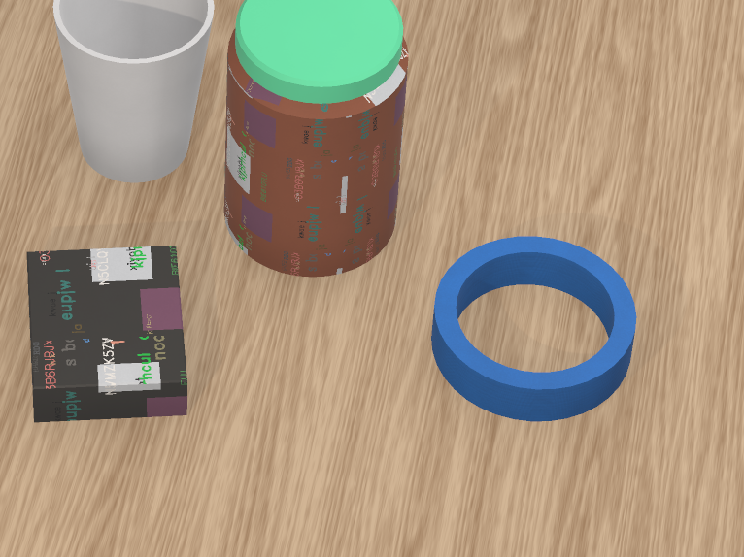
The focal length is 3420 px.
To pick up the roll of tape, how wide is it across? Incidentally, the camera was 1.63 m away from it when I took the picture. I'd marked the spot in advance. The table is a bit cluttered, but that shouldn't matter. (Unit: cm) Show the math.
Distance = 163.0 cm (from the question)
Edge pixels: (433, 316), (632, 341)
Size in the image = sqrt((632 - 433)^2 + (341 - 316)^2) = 201 px
True size = distance * size in the image / focal length = 163.0 * 201 / 3420 = 9.6 cm
